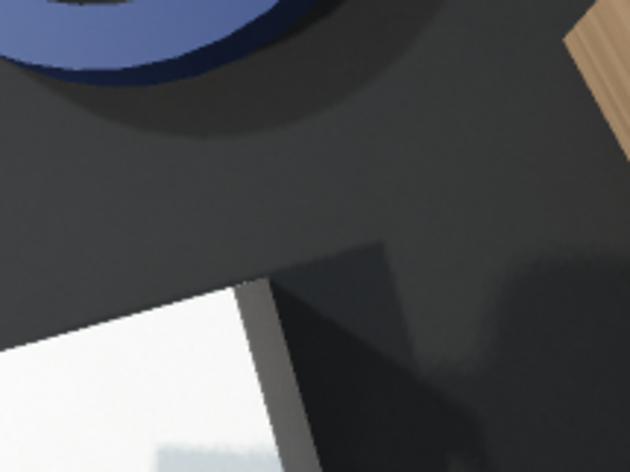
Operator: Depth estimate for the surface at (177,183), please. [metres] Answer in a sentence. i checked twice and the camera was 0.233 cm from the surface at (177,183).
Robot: Roughly 0.233 m. The 0.233 cm figure must have the wrong number or unit.
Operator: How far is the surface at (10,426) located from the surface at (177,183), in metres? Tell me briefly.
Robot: About 0.066 m, straight-line.
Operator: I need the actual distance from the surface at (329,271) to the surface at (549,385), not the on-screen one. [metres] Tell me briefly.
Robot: About 0.043 m, straight-line.
